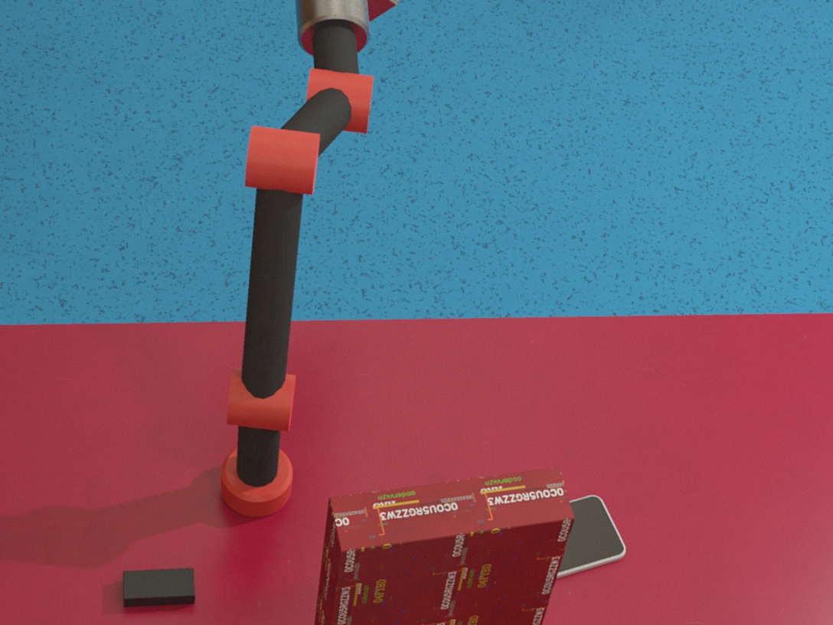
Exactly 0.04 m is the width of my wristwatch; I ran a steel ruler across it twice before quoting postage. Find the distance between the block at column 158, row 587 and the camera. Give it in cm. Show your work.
Actual span ≈ 3.4 cm
Opposite edges: (157, 569), (159, 605)
Apparent span = √((159 - 157)² + (605 - 569)²) = 36 px
Focal length ≈ 2010 px
Distance from the camera = focal length · actual span / apparent span = 2010 · 3.4 / 36 = 189.8 cm
